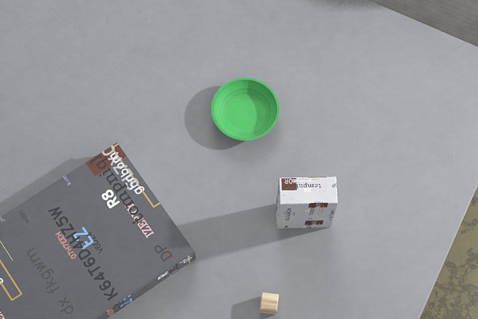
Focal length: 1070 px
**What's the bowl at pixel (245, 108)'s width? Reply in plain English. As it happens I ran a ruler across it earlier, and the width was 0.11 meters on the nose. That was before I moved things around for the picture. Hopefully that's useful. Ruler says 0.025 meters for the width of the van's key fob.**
0.11 meters

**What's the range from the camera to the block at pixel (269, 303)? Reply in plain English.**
The camera is 1.64 meters from the block at pixel (269, 303).

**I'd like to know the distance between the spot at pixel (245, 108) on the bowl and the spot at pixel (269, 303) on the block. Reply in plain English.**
0.34 meters

